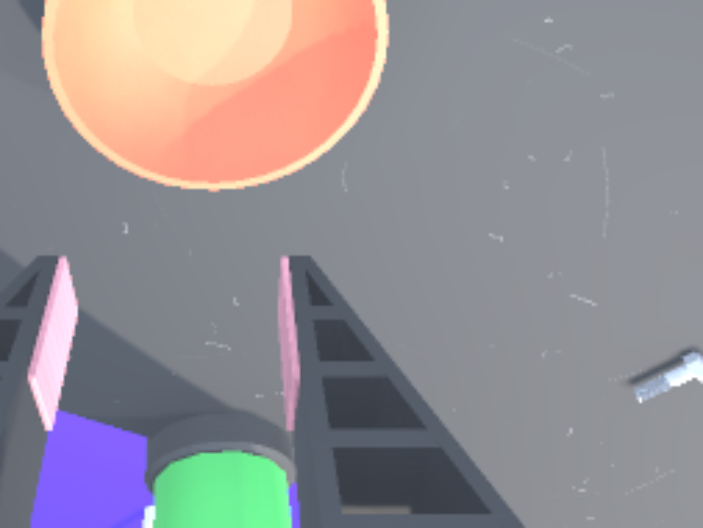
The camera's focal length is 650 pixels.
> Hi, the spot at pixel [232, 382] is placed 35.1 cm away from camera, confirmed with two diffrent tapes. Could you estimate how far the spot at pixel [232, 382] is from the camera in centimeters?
35.1cm
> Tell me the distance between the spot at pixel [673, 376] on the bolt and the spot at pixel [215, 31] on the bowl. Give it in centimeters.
32.3cm
